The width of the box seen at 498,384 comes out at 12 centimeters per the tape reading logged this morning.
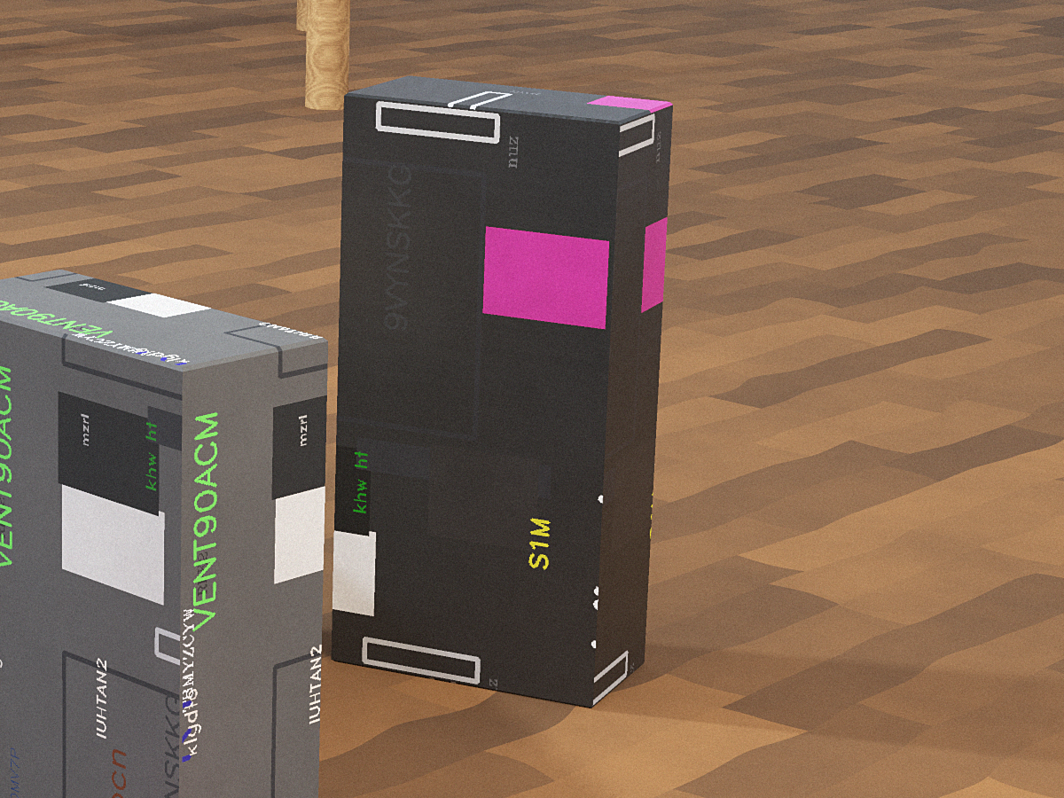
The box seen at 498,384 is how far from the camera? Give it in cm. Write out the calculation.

True size = 12.0 cm (your figure)
Edge pixels: (338, 383), (657, 400)
Size in pixels = sqrt((657 - 338)**2 + (400 - 383)**2) = 319 px
Focal length ~ 2900 px
Distance from the camera = focal length * true size / size in pixels = 2900 * 12.0 / 319 = 109.1 cm
